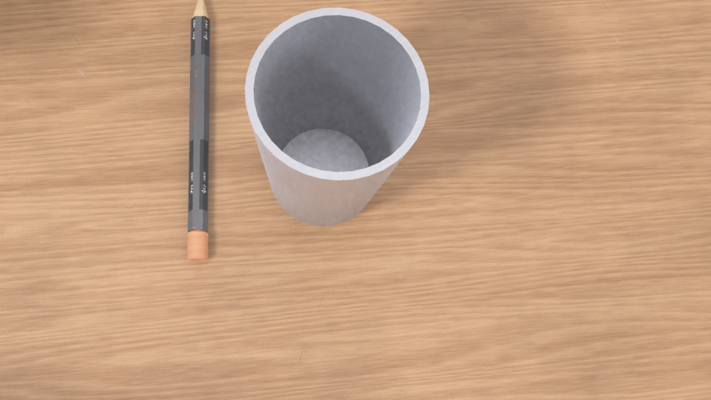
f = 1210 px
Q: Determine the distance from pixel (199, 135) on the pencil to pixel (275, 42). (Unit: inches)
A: 3.7in
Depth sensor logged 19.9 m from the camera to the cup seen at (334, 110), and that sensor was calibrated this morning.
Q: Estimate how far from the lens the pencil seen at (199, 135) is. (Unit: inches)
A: 20.2in
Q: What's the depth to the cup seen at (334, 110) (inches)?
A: I think there's been a mix-up: it looks like 19.9in, not 19.9 m.
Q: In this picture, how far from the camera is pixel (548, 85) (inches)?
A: 21.3in
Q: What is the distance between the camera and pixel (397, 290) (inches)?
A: 20in
